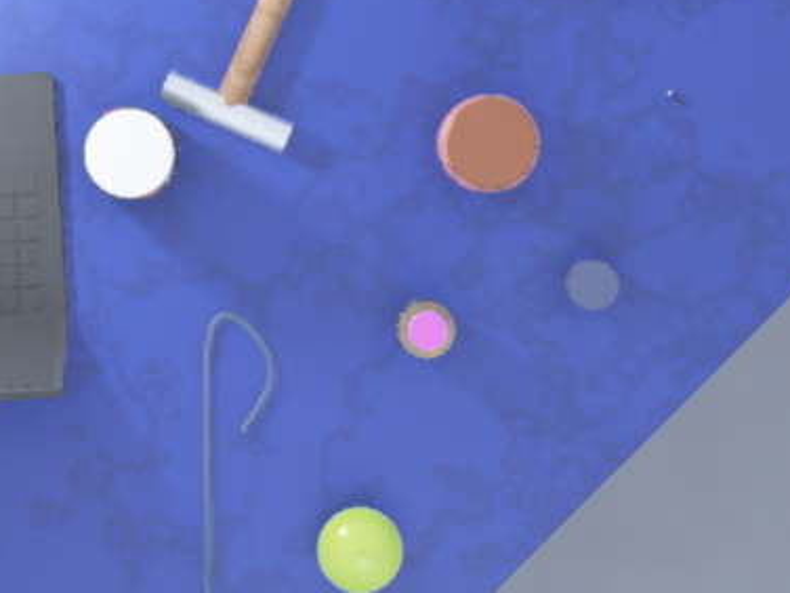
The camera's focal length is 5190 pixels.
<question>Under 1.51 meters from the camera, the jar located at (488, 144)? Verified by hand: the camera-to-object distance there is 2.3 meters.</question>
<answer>No</answer>
